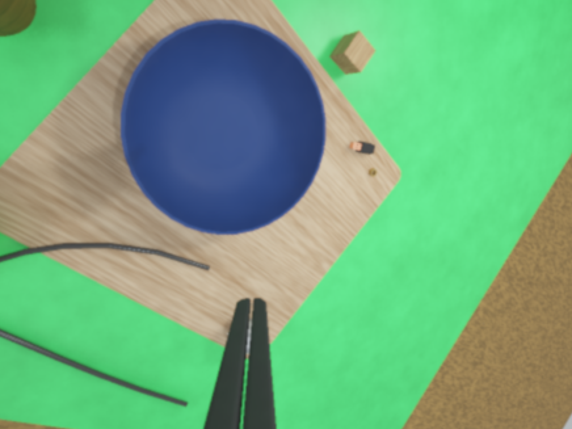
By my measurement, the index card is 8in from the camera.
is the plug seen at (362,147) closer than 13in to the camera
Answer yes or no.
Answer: no
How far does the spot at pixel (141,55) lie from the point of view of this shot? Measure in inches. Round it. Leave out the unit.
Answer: 11
